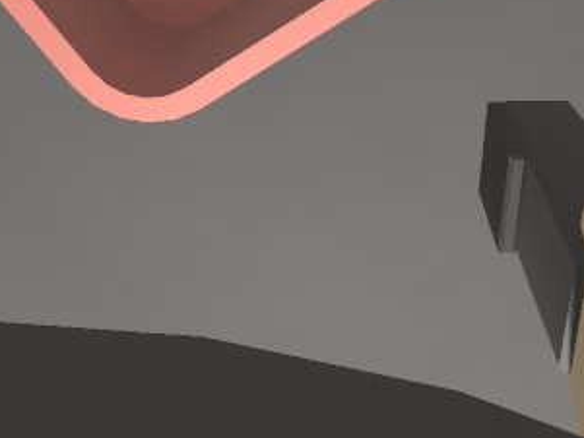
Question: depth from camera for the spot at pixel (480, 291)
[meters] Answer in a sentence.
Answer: The depth is 0.287 m.

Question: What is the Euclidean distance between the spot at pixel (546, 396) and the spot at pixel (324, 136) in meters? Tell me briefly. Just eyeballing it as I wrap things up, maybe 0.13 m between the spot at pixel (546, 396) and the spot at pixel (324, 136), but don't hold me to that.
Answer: Roughly 0.124 m.

